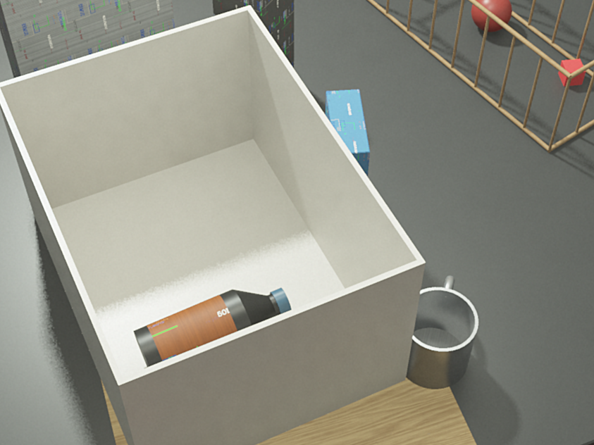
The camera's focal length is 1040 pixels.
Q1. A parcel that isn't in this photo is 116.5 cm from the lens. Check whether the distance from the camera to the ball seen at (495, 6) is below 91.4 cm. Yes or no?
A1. no

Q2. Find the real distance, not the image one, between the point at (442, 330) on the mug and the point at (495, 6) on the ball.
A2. approximately 51.3 cm

